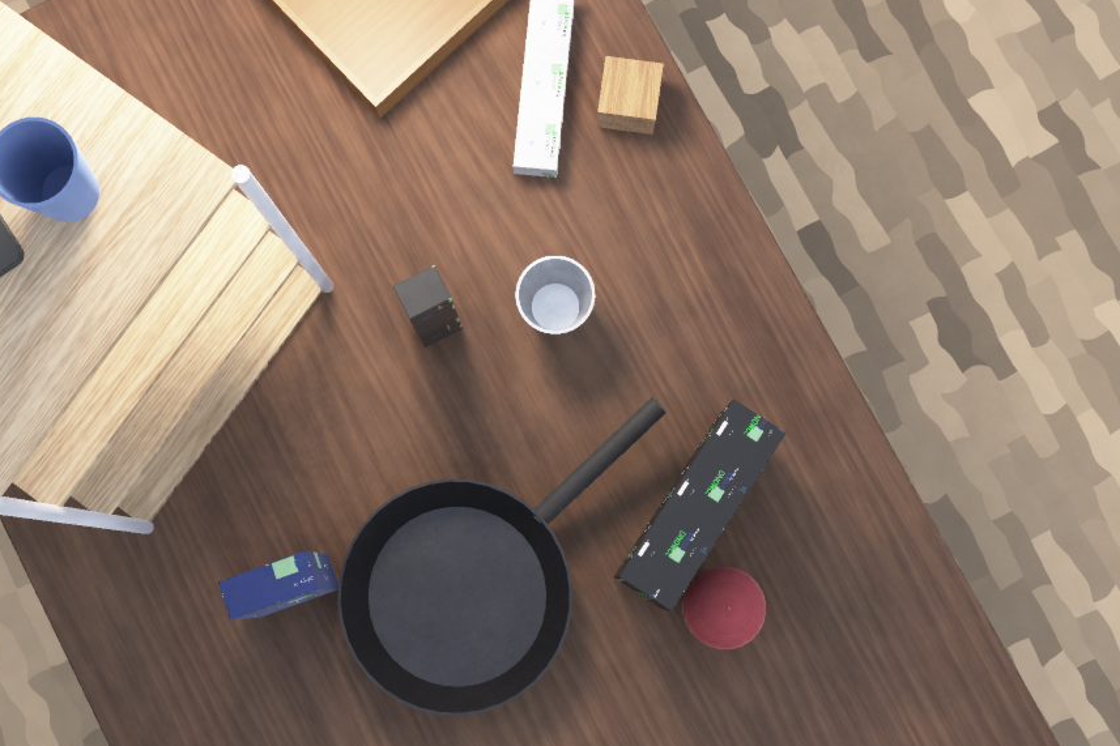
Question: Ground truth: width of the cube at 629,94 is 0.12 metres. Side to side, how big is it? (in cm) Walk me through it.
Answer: Actual span = 12.0 cm (from the question)
No estimate is needed, so the answer is 12.0 cm.
